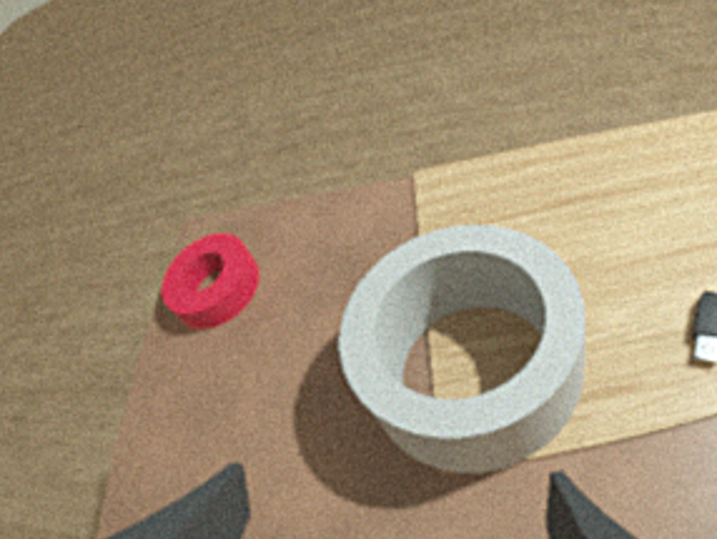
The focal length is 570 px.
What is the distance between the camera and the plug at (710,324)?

23.5 centimetres

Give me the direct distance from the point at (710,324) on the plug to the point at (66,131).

254.2 centimetres

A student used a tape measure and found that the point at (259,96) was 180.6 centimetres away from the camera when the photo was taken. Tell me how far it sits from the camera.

180.6 centimetres

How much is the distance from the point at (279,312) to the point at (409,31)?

167.2 centimetres

